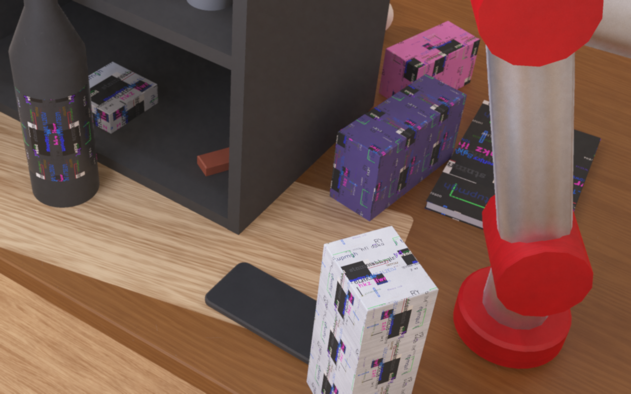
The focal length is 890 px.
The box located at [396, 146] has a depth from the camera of 0.985 metres.
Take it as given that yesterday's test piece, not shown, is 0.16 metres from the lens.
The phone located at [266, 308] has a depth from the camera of 0.911 metres.
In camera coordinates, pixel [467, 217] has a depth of 1.042 metres.
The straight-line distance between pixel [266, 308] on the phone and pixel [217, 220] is 0.142 metres.
